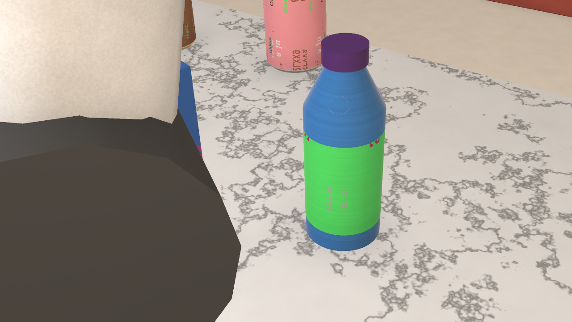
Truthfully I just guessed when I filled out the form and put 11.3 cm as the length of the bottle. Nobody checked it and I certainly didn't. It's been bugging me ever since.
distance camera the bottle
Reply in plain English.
The depth at the bottle is 41.8 cm.
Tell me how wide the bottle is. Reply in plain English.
The physical width of the bottle comes out to 5.3 cm.
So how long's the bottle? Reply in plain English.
The longest visible dimension of the bottle is 15.4 cm.
